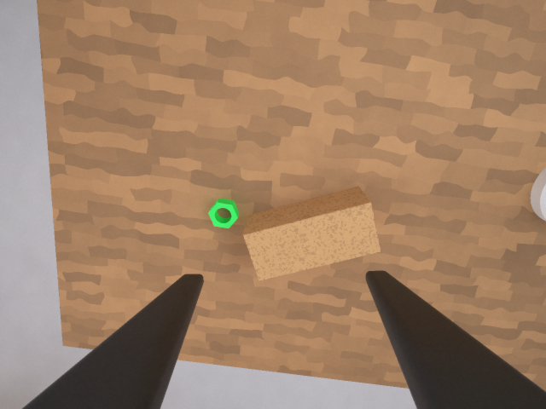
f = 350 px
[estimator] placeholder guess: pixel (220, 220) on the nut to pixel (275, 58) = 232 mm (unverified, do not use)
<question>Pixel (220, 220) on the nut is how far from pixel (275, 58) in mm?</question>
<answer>203 mm</answer>
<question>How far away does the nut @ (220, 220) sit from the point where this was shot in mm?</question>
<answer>441 mm</answer>
